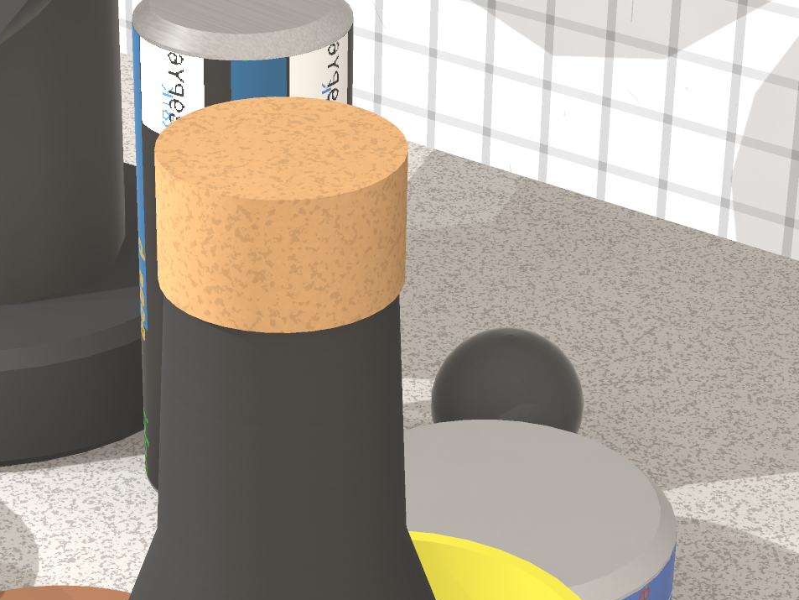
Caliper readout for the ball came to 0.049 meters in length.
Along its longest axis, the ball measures 0.049 meters.
